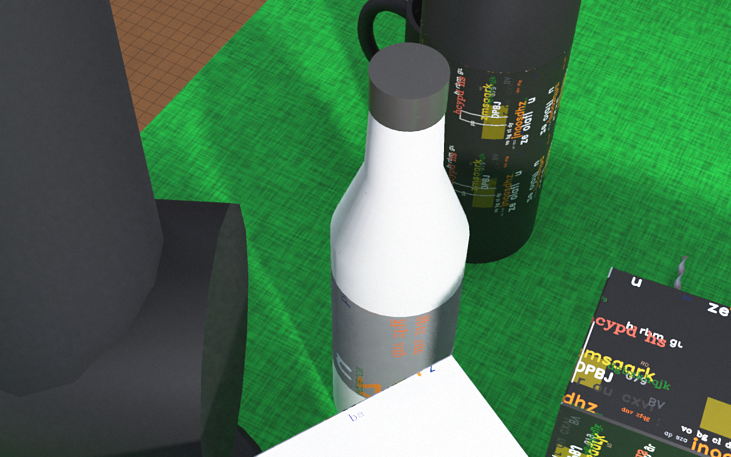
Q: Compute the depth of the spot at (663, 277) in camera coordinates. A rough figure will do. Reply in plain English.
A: The scene depth at the spot at (663, 277) is 63 cm.
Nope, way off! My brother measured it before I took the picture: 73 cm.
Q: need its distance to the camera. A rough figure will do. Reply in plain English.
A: The depth of the spot at (663, 277) is 73 cm.
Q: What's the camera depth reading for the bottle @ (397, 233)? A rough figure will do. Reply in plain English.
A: Measured from the camera, the bottle @ (397, 233) is 51 cm away.
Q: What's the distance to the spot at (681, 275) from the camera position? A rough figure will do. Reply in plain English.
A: The camera sees the spot at (681, 275) at a depth of 72 cm.
